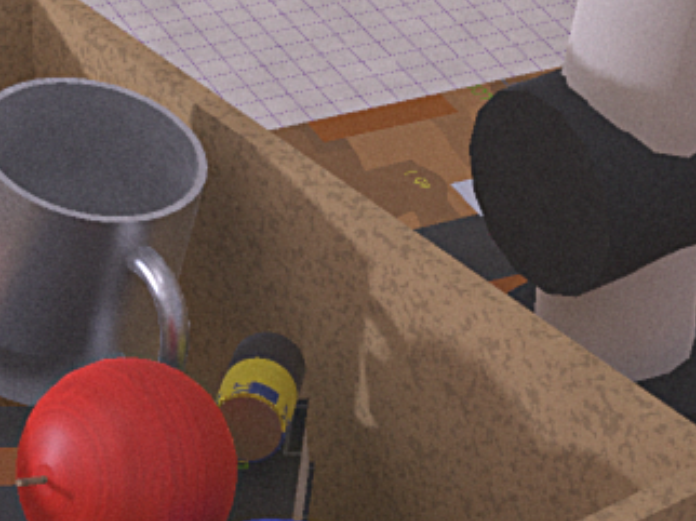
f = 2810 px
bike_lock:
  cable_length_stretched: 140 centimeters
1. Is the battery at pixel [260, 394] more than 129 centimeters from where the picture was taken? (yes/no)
No
